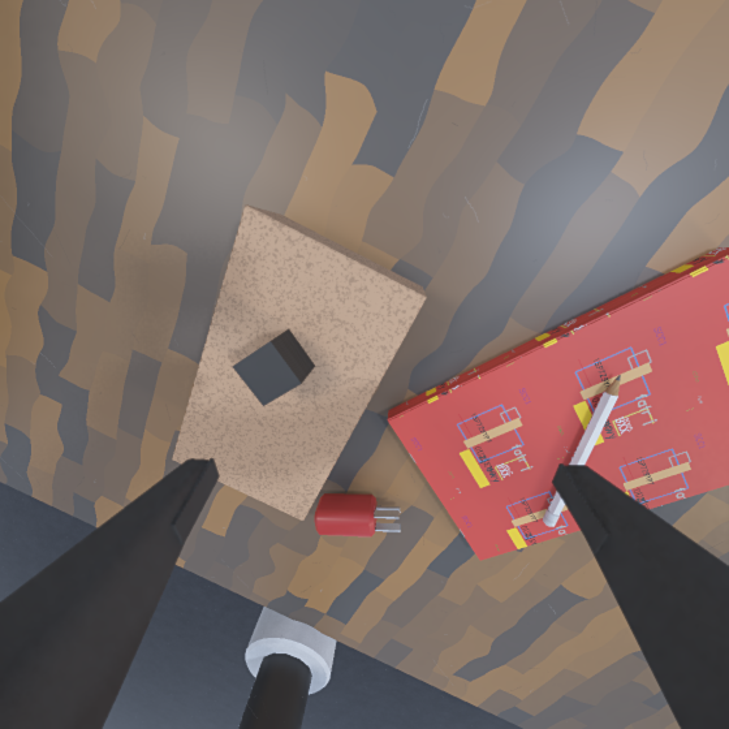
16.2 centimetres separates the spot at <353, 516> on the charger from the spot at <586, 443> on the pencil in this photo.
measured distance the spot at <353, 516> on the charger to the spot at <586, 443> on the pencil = 16.2 centimetres.
